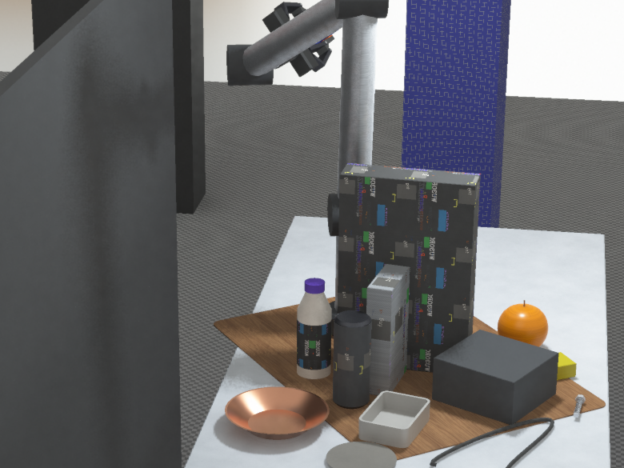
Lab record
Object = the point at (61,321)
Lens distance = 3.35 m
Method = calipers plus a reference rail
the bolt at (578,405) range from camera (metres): 3.31
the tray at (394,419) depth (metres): 3.27
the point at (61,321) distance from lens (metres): 3.35
